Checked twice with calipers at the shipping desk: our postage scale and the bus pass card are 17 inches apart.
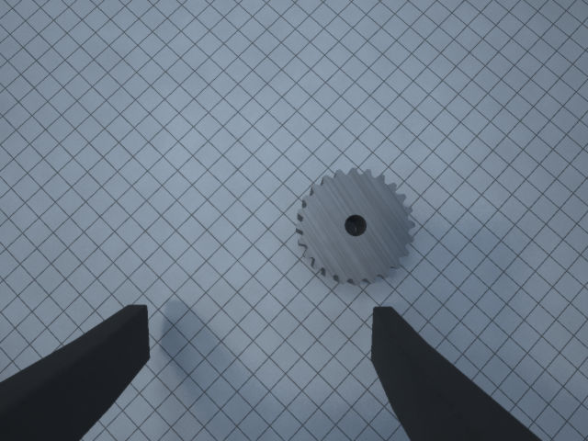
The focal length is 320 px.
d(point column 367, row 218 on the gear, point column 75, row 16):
6 inches
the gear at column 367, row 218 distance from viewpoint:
4 inches
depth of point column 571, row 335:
5 inches
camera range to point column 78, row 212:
5 inches
